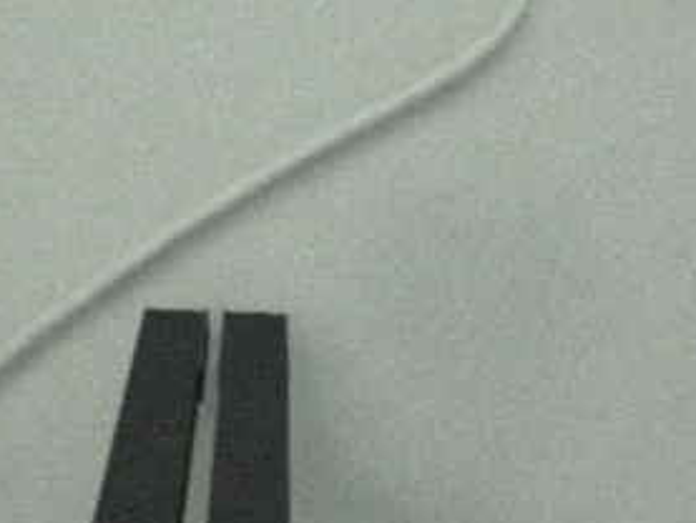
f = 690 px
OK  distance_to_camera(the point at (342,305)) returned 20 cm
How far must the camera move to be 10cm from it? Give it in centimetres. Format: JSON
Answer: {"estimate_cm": 10}
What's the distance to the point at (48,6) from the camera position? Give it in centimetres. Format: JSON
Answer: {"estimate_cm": 19.4}
